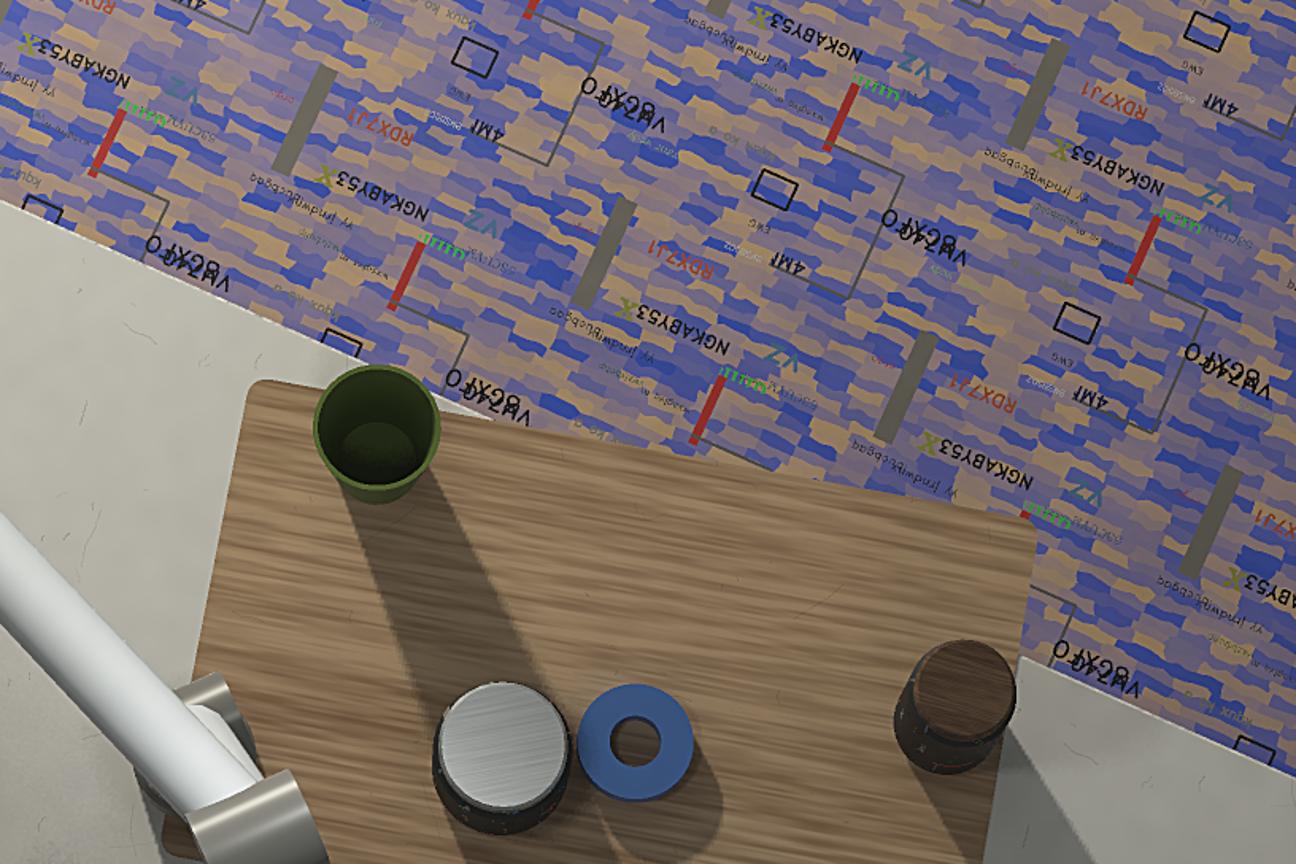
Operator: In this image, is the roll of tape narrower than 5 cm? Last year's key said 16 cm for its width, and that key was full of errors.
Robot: no
